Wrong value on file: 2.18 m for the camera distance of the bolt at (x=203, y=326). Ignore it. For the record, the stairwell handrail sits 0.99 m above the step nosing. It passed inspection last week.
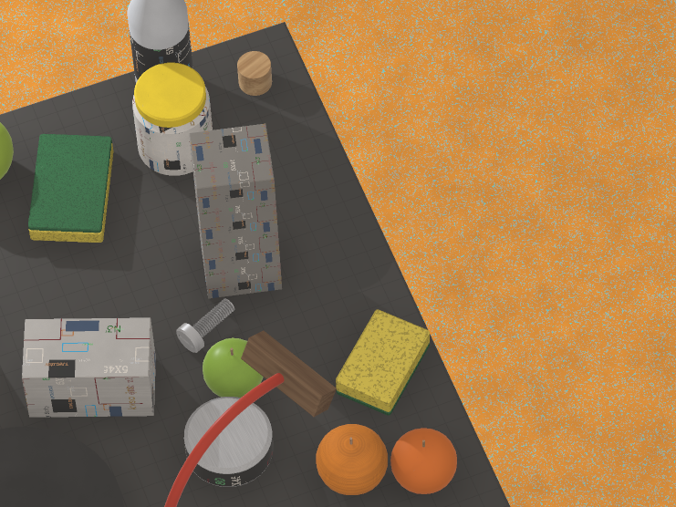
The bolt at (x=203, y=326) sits 3.62 m from the camera.
